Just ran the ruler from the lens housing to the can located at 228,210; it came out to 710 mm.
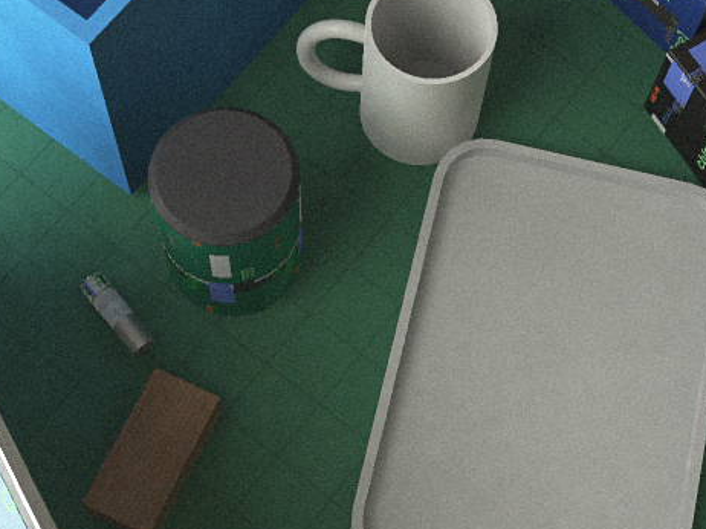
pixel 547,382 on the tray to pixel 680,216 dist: 124 mm
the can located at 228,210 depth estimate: 710 mm
